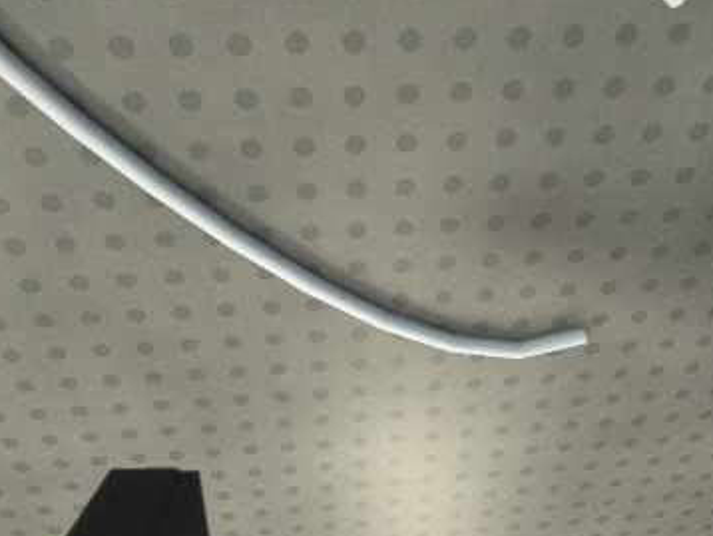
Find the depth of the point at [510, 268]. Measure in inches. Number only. 9
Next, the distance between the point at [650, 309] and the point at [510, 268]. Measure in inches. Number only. 2
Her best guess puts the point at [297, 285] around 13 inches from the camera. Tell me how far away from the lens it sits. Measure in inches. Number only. 8
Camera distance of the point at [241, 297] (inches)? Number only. 9
